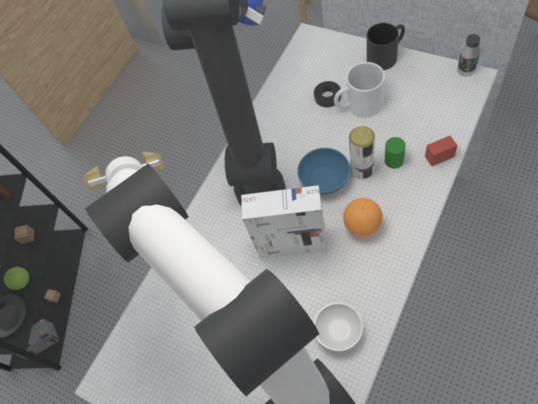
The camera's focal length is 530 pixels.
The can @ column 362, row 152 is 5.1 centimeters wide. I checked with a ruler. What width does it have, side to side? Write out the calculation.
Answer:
Actual size = 5.1 cm (as stated)
So the width is 5.1 cm.
